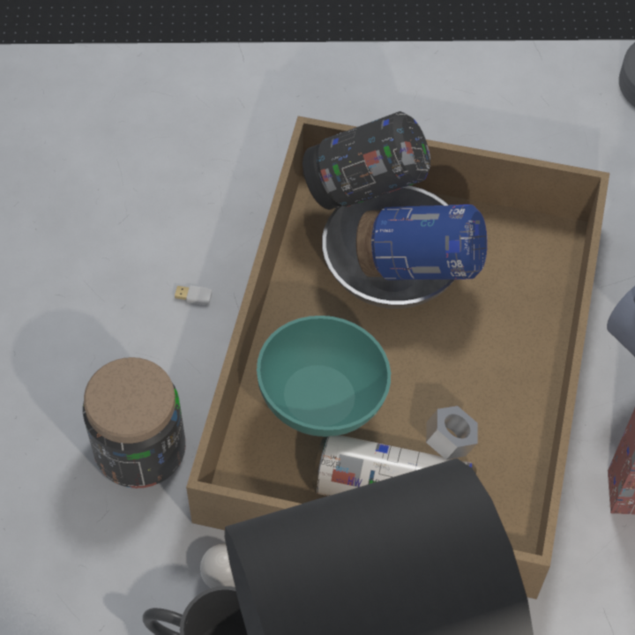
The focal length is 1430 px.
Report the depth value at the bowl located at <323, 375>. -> around 1.27 m
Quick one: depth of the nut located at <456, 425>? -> around 1.23 m
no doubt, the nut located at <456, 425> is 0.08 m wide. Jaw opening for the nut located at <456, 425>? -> 0.08 m
